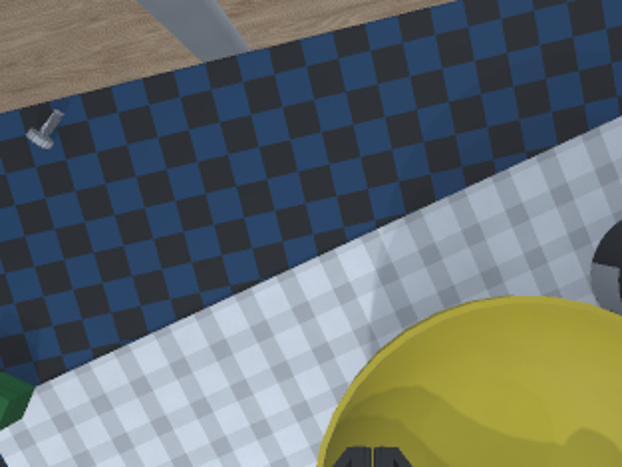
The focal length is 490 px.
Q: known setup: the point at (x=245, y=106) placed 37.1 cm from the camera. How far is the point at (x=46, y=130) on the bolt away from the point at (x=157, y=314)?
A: ~15.3 cm
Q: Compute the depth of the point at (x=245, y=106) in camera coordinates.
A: 37.1 cm
